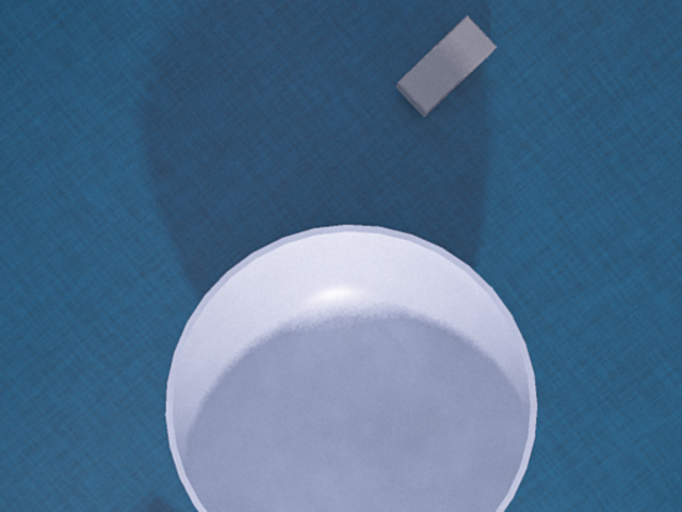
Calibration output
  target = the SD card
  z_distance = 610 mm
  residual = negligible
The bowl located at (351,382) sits 307 mm from the camera.
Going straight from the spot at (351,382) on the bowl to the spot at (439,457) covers 61 mm.
